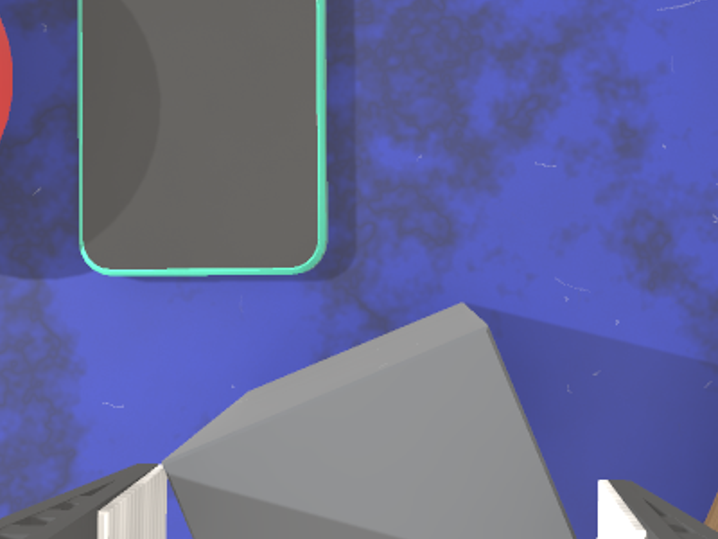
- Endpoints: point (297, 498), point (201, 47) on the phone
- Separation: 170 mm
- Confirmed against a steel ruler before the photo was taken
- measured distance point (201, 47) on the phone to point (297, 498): 170 mm
